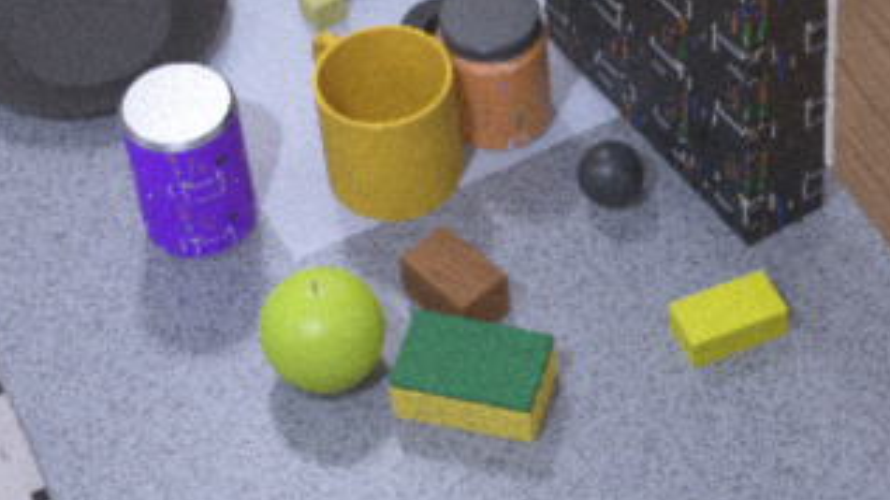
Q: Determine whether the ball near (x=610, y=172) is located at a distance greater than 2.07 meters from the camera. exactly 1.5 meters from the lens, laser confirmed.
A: no
